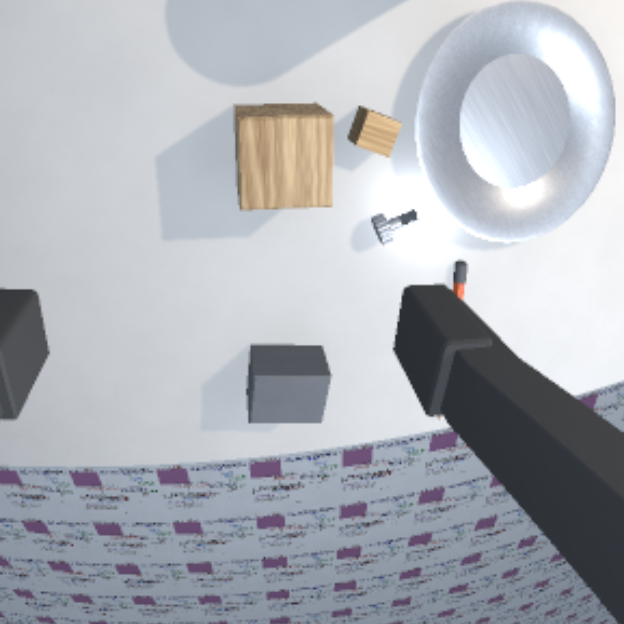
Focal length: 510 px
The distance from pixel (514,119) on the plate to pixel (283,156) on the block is 17 centimeters.
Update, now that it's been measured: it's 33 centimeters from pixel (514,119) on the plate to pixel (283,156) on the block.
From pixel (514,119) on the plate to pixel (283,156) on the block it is 33 centimeters.
